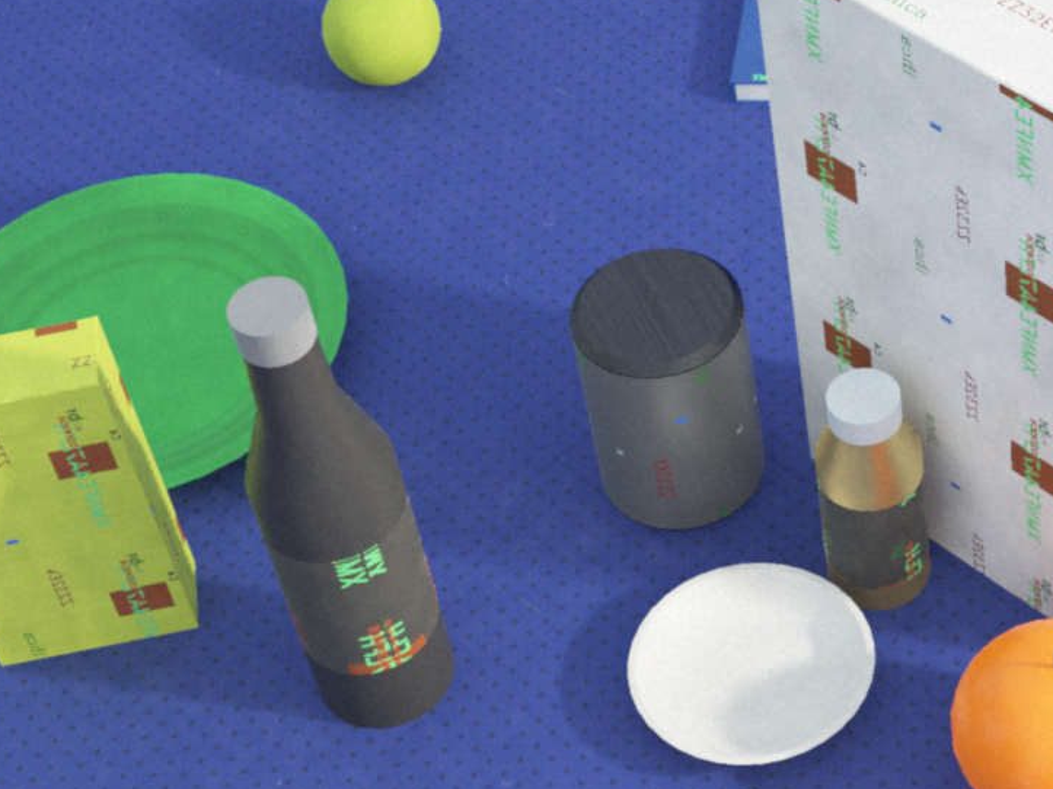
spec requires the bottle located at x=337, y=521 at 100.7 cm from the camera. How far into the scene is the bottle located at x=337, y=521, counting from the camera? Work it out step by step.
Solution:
True span ~ 5.9 cm
Endpoints: (259, 527), (401, 476)
Apparent span = sqrt((401 - 259)**2 + (527 - 476)**2) = 151 px
Focal length ~ 2830 px
Distance from the camera = focal length * true span / apparent span = 2830 * 5.9 / 151 = 110.6 cm
